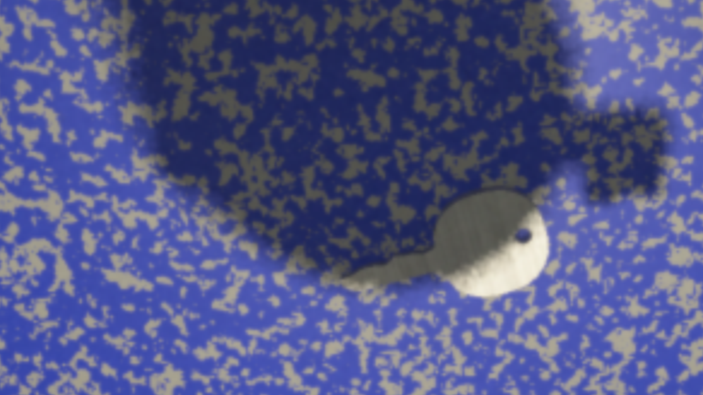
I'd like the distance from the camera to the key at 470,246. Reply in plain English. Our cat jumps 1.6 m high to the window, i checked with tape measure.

Roughly 0.192 m.

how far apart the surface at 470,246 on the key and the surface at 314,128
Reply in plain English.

About 0.045 m apart.

